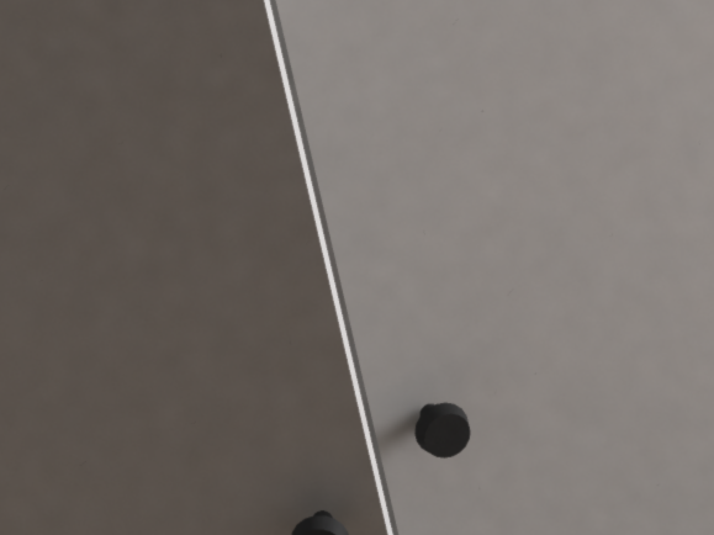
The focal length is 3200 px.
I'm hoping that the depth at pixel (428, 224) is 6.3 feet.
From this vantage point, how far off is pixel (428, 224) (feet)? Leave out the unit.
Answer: 5.1
